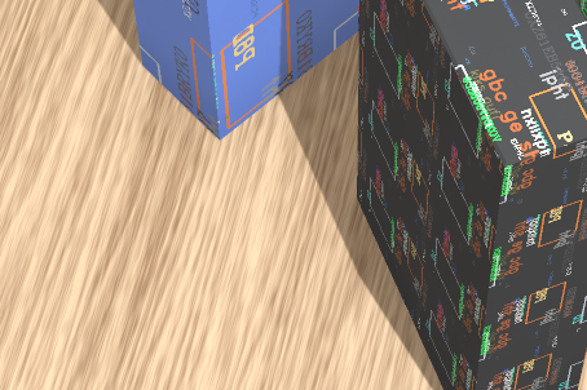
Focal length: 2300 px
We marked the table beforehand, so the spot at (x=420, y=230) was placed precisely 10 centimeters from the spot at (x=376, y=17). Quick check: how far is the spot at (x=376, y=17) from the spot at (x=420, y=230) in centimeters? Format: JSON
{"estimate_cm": 10}
